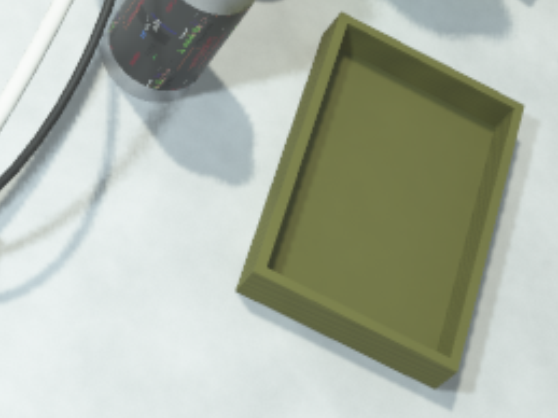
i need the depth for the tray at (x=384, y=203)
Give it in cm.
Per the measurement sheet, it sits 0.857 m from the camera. 85.7
